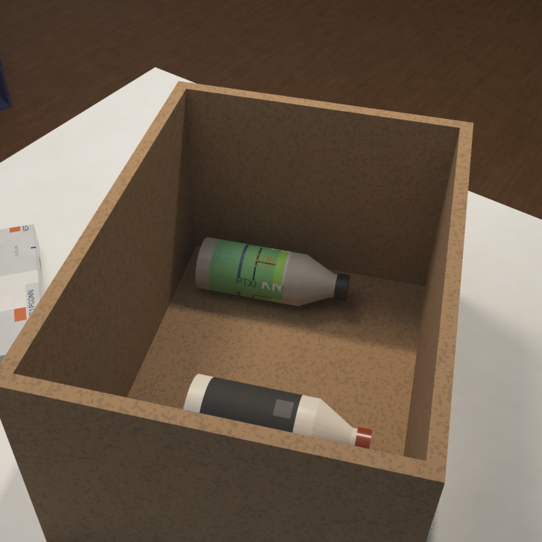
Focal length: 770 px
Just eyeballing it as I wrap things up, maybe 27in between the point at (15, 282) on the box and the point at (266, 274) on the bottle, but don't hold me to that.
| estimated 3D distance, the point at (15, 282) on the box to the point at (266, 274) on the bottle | 10.7in |
